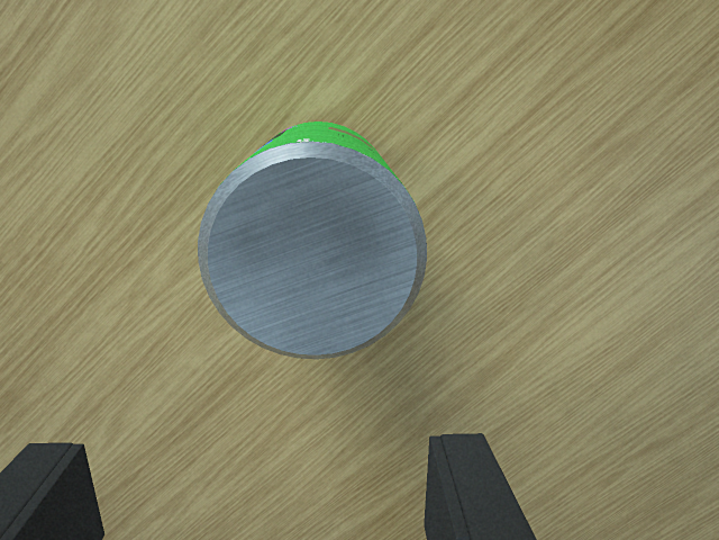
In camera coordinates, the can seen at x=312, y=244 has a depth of 6 in.
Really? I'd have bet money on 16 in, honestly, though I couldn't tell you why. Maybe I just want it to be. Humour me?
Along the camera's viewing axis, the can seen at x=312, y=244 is 6 in out.
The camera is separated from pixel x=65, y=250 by 10.2 in.
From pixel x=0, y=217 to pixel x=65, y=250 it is 1.4 in.
